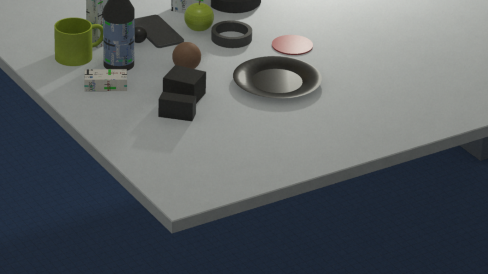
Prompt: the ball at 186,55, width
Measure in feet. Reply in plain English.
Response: I'd say 0.2 feet.

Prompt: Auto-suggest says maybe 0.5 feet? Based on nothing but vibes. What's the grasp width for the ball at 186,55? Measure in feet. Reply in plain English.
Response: The ball at 186,55: about 0.2 feet.

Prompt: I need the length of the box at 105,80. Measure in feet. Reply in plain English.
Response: Roughly 0.3 feet.

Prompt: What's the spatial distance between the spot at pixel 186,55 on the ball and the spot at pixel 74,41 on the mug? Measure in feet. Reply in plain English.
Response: About 0.8 feet apart.

